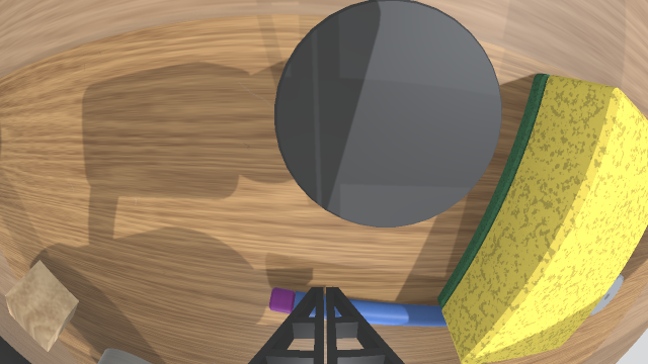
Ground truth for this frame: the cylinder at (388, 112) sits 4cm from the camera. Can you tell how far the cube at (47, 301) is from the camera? 12cm
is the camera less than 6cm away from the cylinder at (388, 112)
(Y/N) Y
